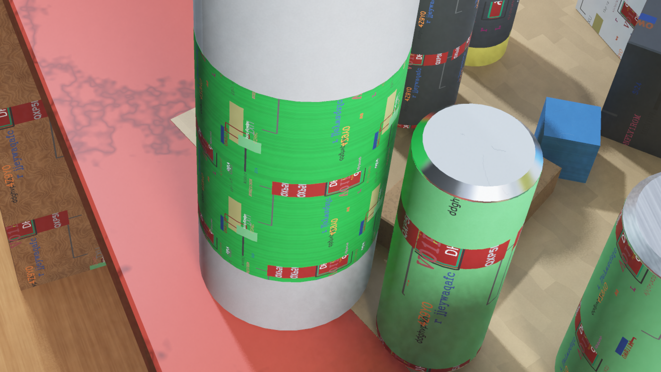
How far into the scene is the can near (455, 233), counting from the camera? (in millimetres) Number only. 420
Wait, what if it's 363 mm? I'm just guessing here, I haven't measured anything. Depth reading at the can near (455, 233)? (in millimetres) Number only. 420
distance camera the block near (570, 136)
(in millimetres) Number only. 572
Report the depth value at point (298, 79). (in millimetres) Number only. 387
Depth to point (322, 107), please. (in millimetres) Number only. 399
